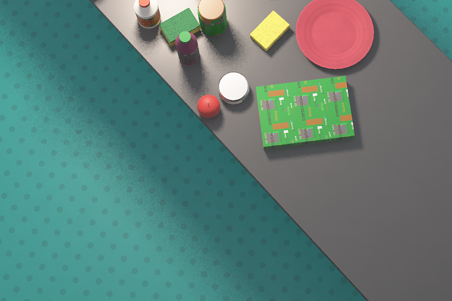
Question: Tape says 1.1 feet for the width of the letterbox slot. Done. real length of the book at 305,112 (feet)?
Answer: 0.8 feet

